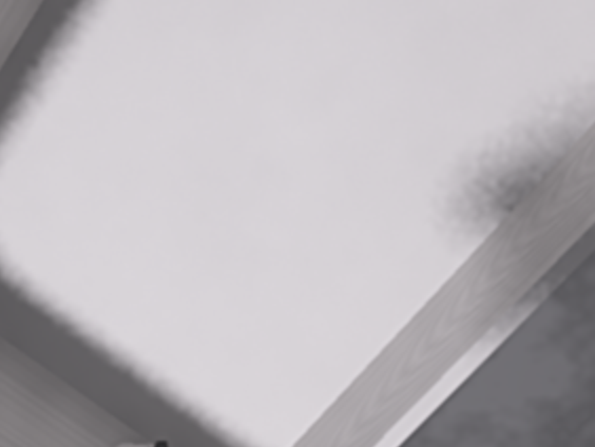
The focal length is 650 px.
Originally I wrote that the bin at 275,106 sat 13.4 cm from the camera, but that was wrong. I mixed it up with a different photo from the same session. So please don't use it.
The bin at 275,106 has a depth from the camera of 19.9 cm.
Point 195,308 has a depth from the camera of 22 cm.
